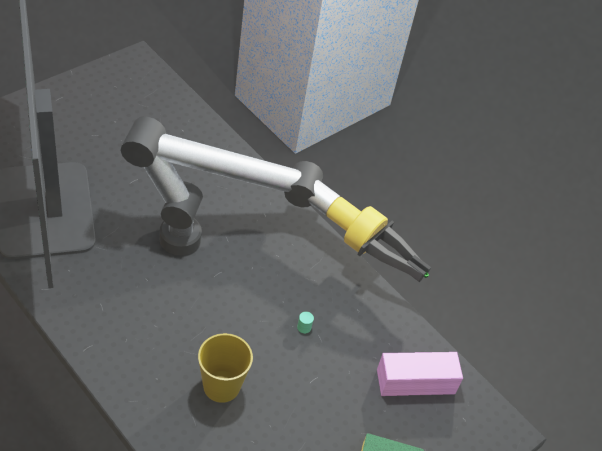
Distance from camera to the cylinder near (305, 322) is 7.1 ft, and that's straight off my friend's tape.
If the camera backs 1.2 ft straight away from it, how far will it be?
8.3 ft
